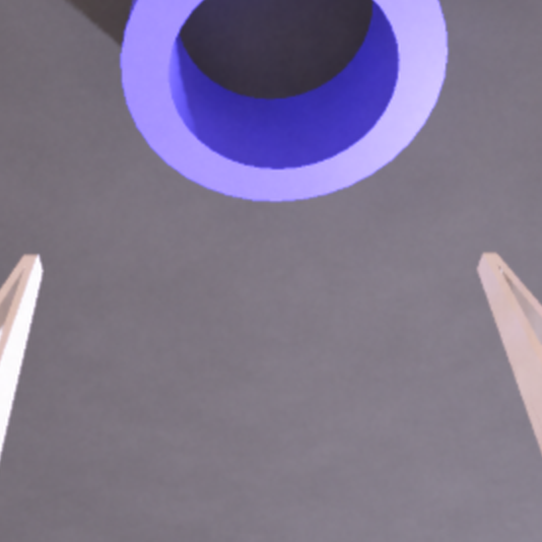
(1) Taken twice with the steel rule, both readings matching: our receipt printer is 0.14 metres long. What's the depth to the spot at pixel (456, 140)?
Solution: It's 0.295 metres away.
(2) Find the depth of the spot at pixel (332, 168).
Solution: Its depth is about 0.242 metres.
